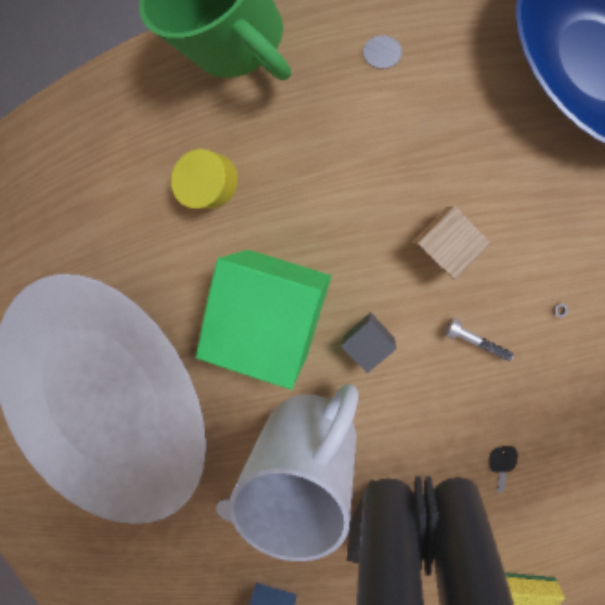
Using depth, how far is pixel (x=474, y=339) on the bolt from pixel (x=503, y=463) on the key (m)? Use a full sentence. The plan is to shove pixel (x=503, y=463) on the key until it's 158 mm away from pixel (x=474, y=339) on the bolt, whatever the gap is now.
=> Measured point to point, pixel (x=474, y=339) on the bolt and pixel (x=503, y=463) on the key are 0.114 metres apart.
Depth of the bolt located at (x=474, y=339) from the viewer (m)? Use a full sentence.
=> Along the camera's viewing axis, the bolt located at (x=474, y=339) is 0.275 metres out.
